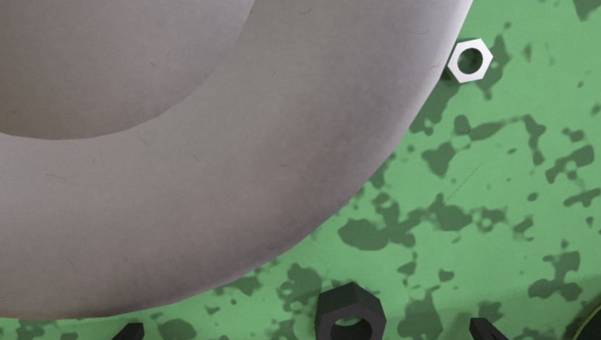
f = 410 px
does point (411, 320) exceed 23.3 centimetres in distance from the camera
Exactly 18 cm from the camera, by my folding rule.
No

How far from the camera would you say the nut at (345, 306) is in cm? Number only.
16

